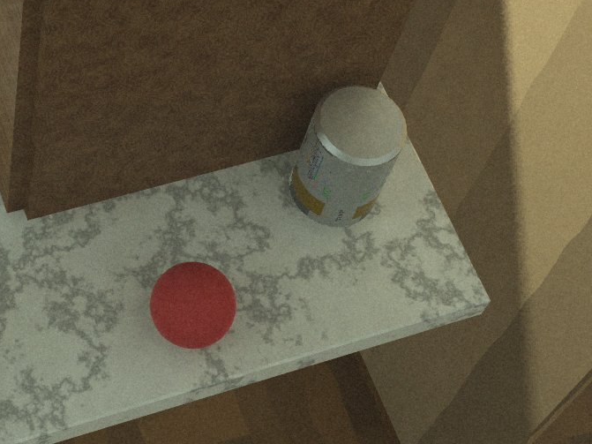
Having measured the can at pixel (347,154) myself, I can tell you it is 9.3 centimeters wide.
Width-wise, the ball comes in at 8.4 centimeters.
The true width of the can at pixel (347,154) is 9.3 centimeters.
